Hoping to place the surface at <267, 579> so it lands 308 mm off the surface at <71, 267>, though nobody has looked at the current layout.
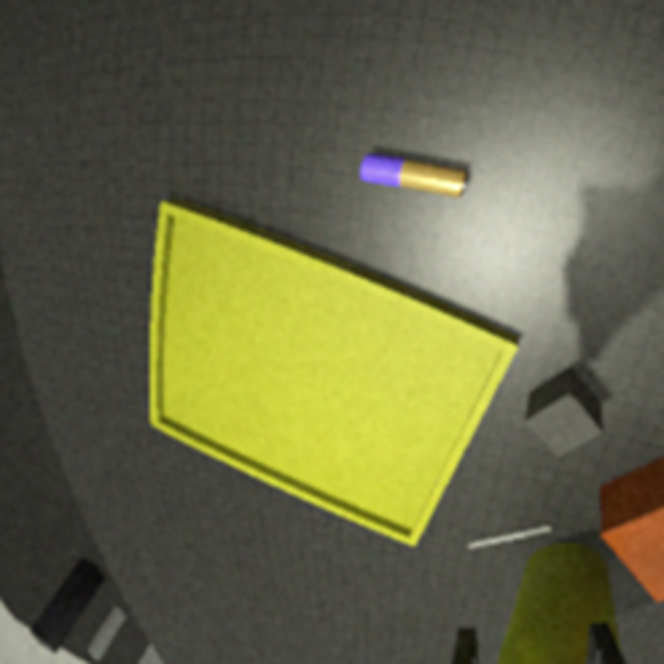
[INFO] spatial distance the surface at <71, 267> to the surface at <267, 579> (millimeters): 329
